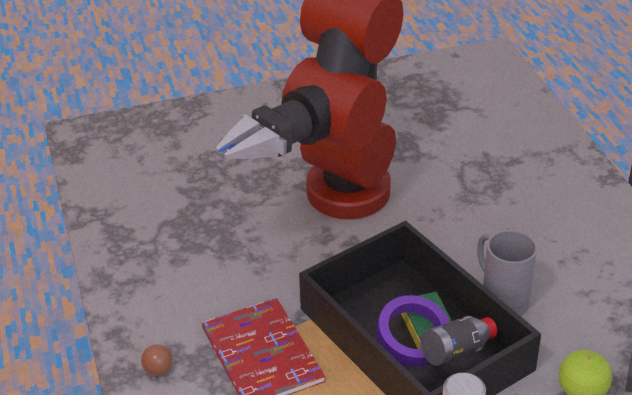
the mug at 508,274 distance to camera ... 1.65 m
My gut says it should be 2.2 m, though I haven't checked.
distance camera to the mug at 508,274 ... 1.65 m
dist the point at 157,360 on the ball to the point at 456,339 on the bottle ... 0.42 m
